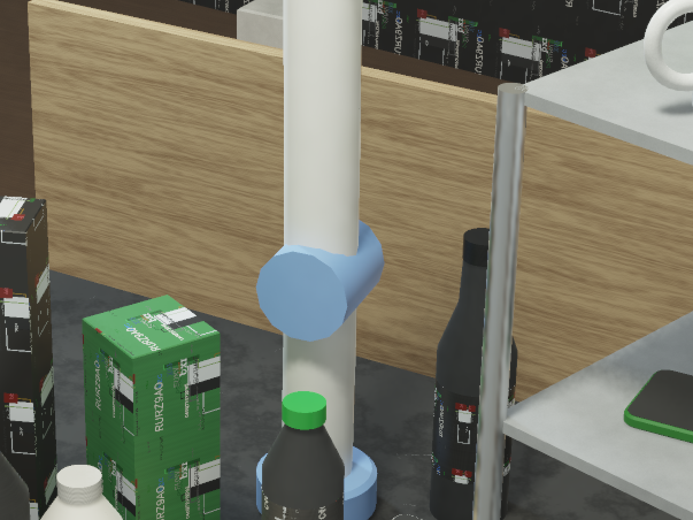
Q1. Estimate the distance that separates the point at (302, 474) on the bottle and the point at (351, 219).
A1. 0.19 m

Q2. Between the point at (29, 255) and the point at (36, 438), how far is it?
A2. 0.14 m

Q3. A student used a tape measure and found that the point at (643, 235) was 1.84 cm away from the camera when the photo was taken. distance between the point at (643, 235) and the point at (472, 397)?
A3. 0.34 m

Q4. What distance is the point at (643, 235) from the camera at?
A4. About 1.84 m, going by the photo. Is 1.84 cm a typo?

